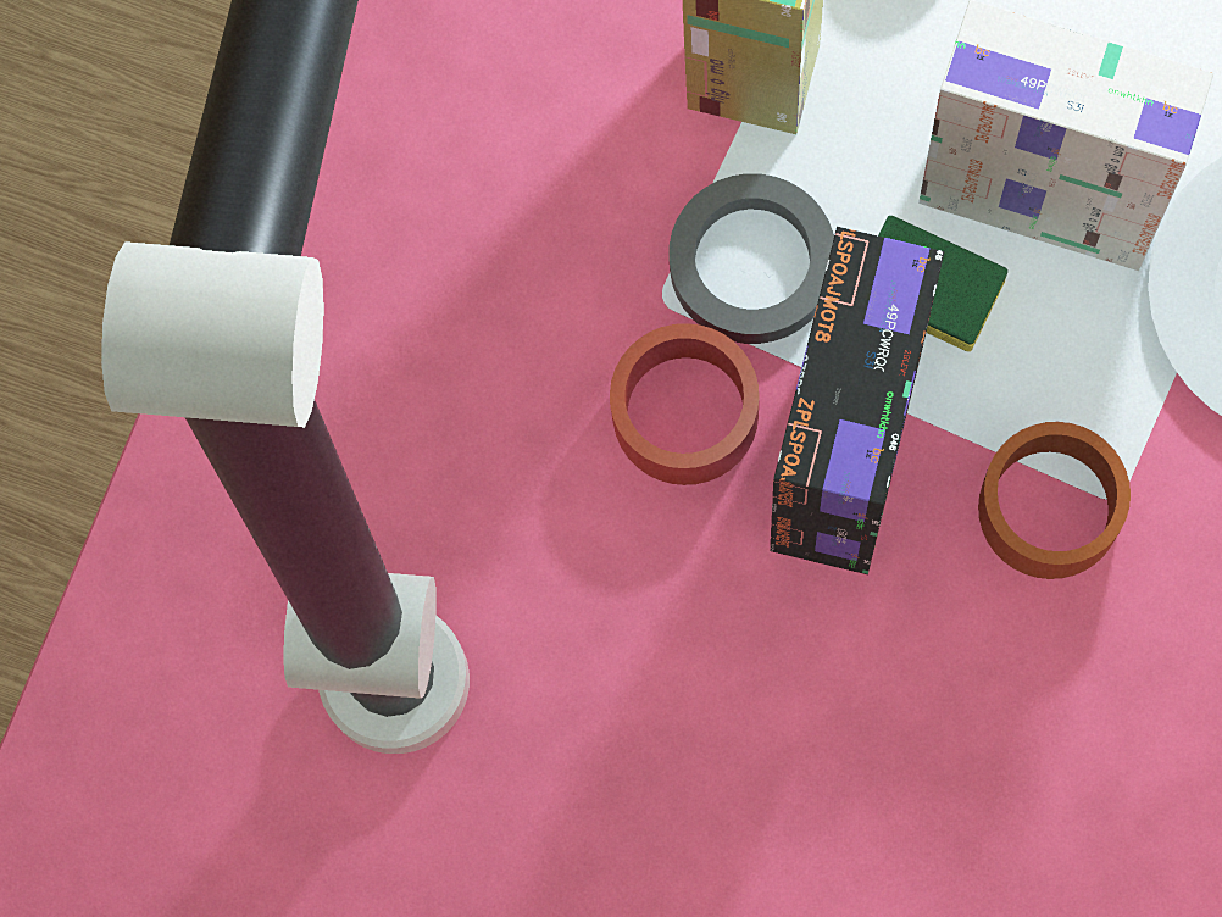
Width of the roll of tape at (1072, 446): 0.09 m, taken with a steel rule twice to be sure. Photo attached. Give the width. 0.09 m.
